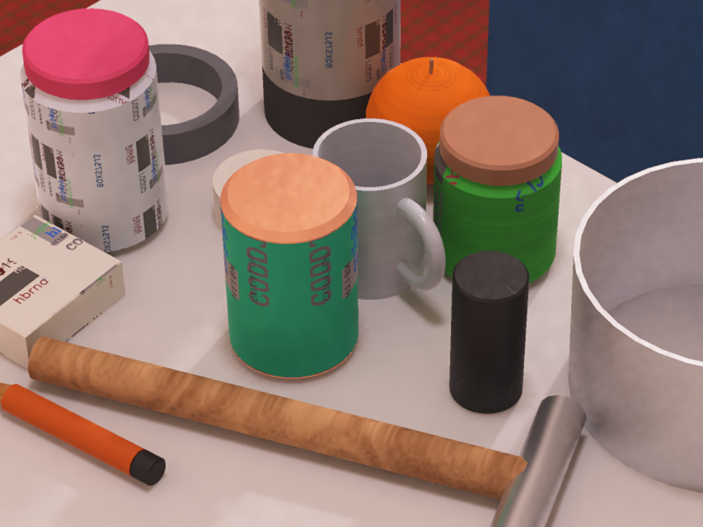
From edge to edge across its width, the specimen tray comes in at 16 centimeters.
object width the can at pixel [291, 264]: 7.3 centimeters
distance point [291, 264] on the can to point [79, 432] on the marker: 14.7 centimeters
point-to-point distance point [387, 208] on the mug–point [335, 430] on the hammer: 14 centimeters
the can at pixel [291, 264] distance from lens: 114.7 centimeters
